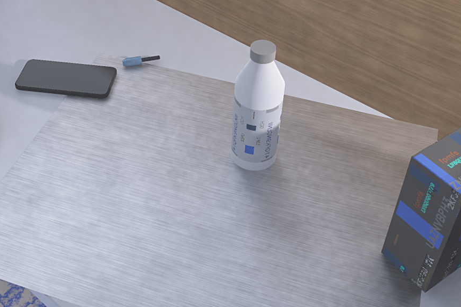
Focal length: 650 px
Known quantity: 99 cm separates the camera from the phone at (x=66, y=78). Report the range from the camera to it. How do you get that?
Depth ≈ 99.0 cm (given)
No estimate is needed, so the answer is 99.0 cm.
